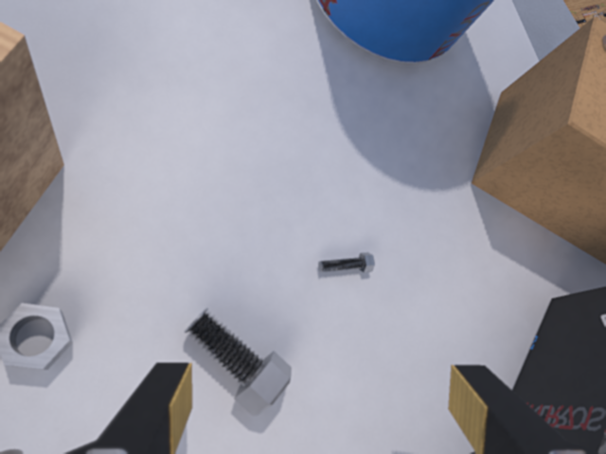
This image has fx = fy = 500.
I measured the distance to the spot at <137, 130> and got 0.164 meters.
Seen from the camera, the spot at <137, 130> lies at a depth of 0.164 meters.
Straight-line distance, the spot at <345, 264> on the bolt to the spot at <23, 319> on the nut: 0.096 meters.
